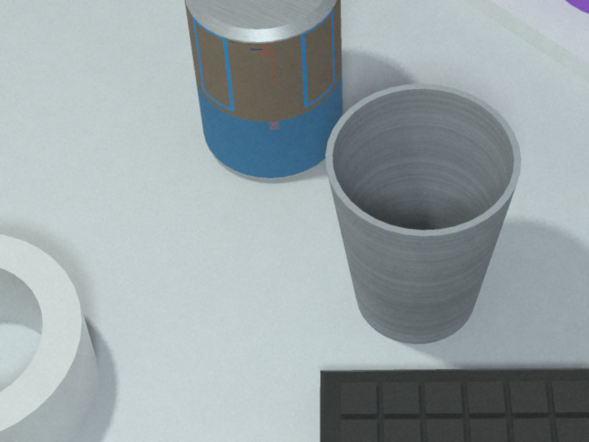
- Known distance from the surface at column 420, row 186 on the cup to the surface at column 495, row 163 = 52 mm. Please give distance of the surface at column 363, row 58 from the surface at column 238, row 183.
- about 107 mm
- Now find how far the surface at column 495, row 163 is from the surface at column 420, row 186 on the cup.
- 52 mm
